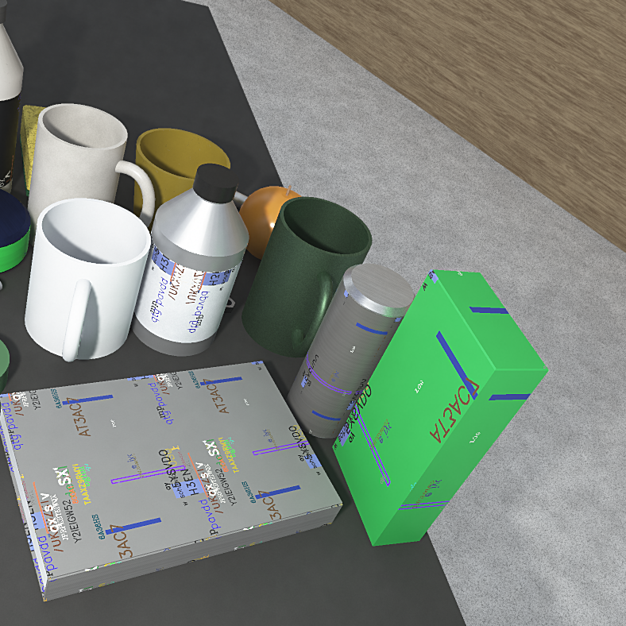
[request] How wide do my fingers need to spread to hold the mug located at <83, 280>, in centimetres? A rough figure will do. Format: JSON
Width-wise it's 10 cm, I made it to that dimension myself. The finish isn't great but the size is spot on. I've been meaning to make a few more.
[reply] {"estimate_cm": 10}
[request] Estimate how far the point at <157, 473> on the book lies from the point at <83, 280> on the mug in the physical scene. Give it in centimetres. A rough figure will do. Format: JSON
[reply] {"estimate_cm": 18}
